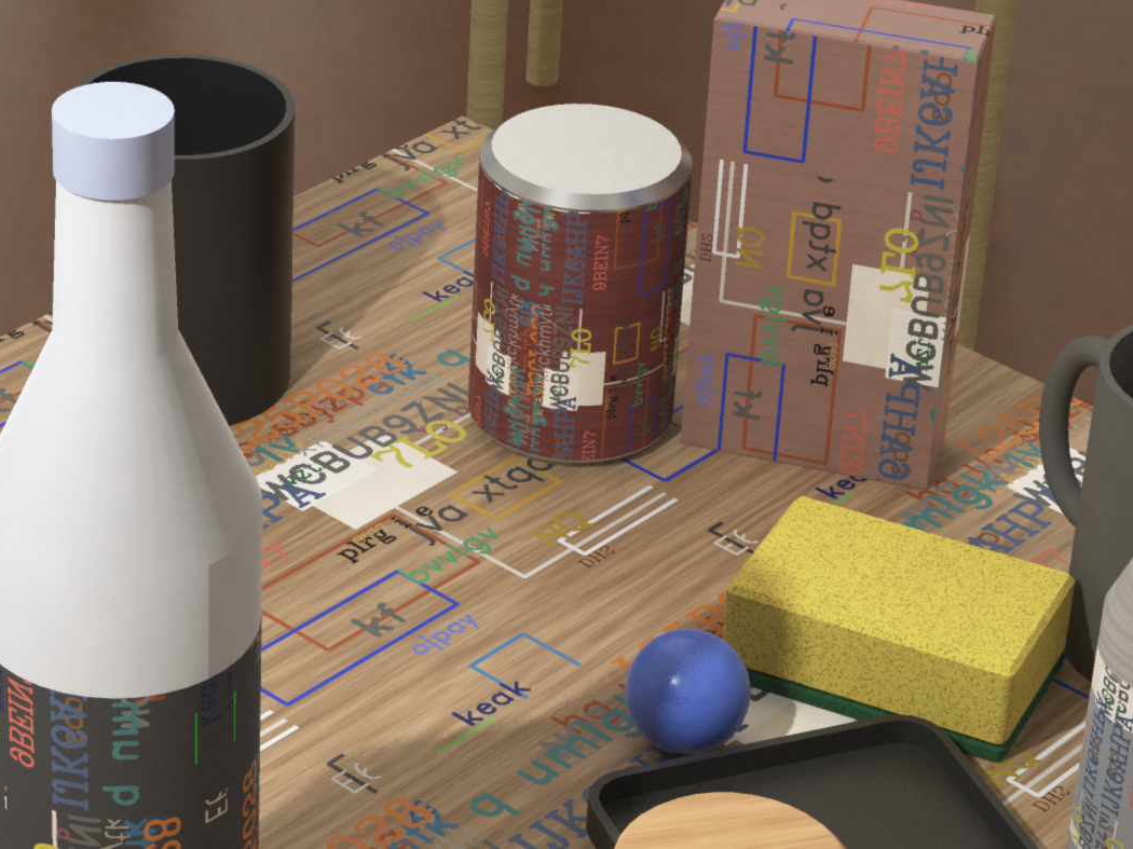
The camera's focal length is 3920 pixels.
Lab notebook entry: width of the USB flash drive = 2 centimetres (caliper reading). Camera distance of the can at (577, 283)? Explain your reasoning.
Real size ~ 7.3 cm
Edges: (473, 278), (682, 291)
Size in the image = sqrt((682 - 473)**2 + (291 - 278)**2) = 209 px
Depth = focal length * real size / size in the image = 3920 * 7.3 / 209 = 136.9 cm
